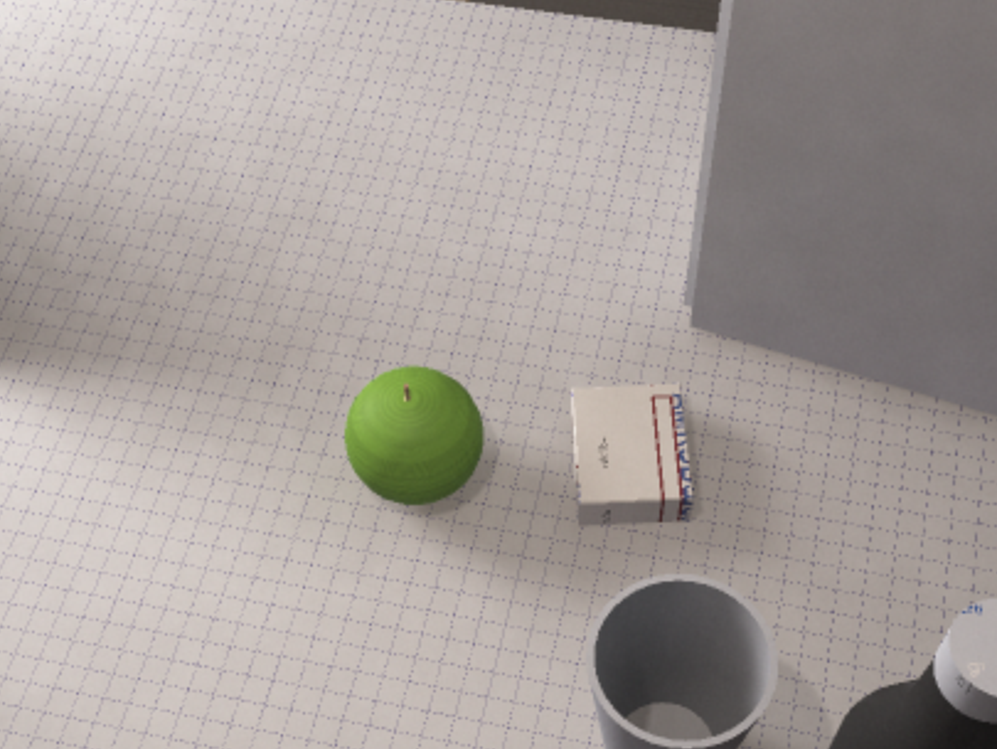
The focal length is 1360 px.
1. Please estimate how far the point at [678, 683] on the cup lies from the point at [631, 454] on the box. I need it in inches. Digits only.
4.7
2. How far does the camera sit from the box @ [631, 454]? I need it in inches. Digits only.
25.6
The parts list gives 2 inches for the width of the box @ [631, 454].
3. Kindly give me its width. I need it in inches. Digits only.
2
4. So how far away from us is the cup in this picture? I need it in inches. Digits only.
21.9
